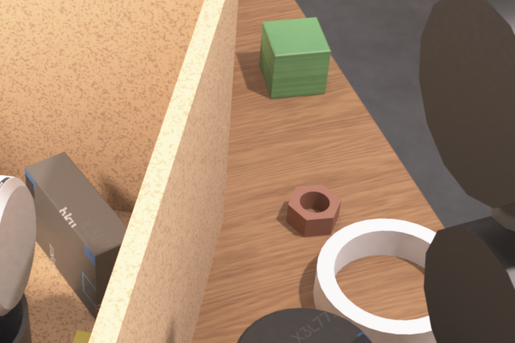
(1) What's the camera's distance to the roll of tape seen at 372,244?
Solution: 0.796 meters
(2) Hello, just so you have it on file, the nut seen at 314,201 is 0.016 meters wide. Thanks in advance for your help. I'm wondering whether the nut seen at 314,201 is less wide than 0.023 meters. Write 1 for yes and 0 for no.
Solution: 1
